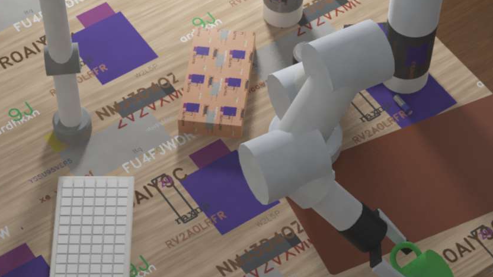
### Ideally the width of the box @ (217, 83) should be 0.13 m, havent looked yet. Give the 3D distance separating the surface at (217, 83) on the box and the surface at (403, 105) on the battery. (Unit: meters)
0.34

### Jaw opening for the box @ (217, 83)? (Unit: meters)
0.11

